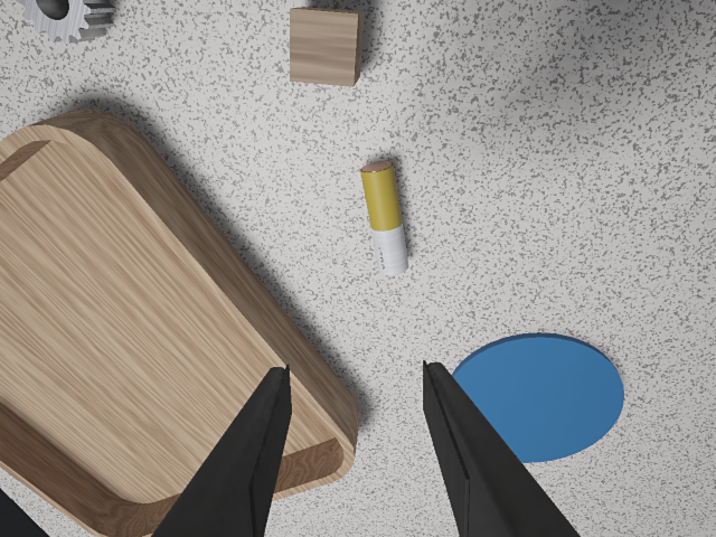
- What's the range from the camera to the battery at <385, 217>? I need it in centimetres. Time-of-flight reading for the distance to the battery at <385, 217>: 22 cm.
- The depth is 22 cm.
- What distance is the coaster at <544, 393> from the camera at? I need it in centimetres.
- That's 27.7 cm.
